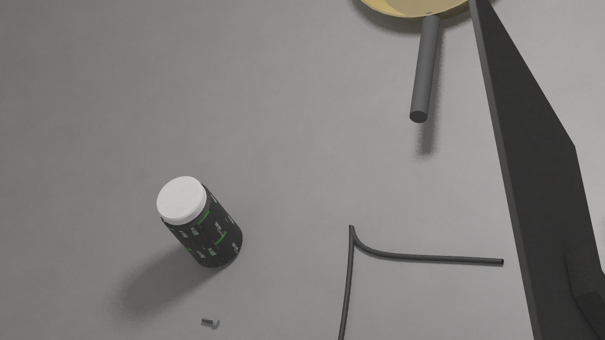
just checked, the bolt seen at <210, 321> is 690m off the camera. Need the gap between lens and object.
Roughly 3.2m. The 690m figure must have the wrong number or unit.

